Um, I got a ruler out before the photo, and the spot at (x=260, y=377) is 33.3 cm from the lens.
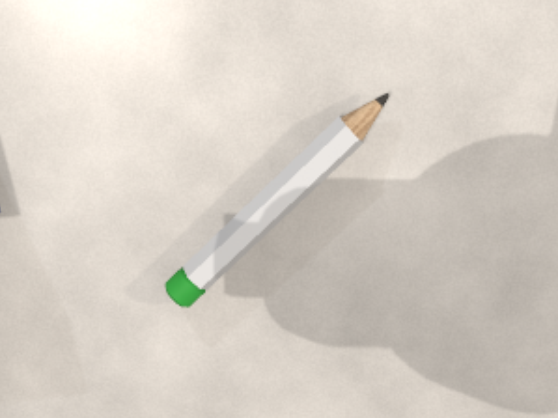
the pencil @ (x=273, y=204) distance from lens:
30 cm
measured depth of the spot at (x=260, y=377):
33.3 cm
